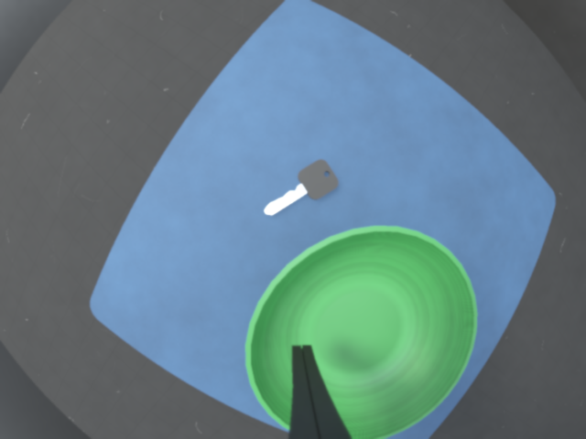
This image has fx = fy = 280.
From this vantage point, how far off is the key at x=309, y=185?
188 millimetres
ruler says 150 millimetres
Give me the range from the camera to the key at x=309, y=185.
150 millimetres
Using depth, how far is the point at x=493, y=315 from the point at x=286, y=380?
148 millimetres
